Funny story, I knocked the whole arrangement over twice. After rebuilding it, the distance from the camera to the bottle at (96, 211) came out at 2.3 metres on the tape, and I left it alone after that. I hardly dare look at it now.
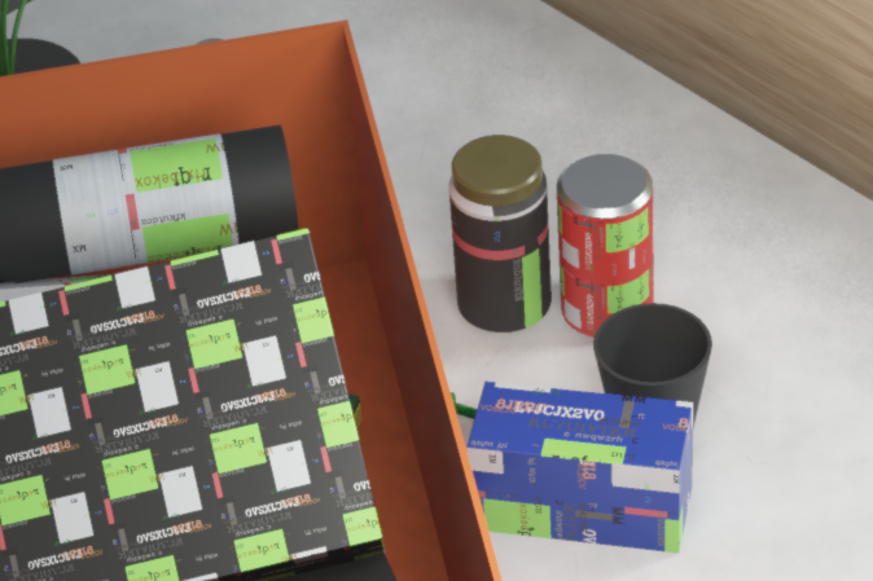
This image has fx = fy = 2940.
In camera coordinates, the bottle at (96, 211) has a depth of 2.3 metres.
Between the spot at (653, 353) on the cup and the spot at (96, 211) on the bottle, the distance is 0.5 metres.
